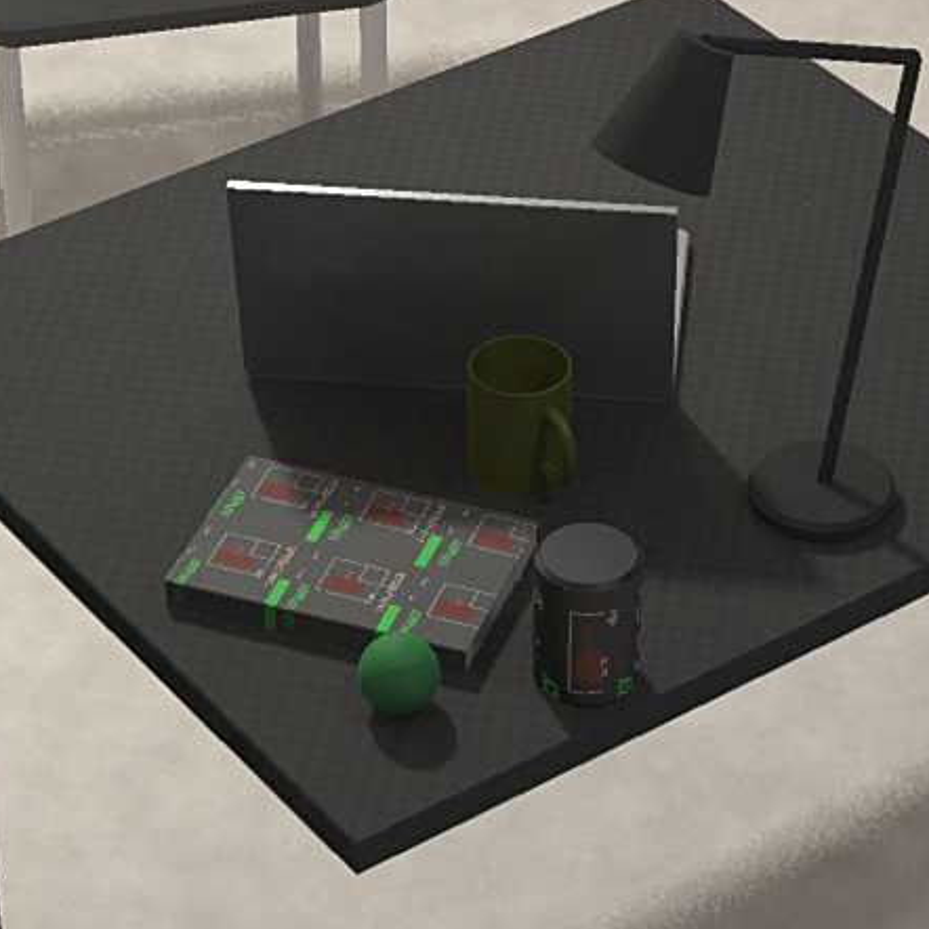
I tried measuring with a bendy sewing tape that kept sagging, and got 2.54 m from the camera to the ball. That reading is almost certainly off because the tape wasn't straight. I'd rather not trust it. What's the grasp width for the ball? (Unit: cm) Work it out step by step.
Distance ≈ 265.0 cm
Edge pixels: (358, 673), (438, 673)
Apparent size = 438 − 358 = 80 px
Focal length ≈ 3880 px
Real size = distance × apparent size / focal length = 265.0 × 80 / 3880 = 5.5 cm
